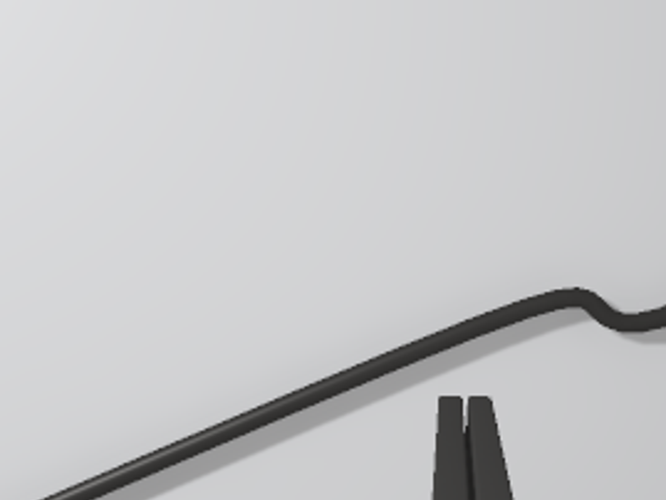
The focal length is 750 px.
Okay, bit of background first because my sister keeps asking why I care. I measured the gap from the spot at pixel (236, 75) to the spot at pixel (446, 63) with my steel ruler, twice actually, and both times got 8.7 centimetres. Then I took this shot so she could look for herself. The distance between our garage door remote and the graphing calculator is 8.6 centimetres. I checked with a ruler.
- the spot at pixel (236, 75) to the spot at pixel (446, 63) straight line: 8.7 centimetres
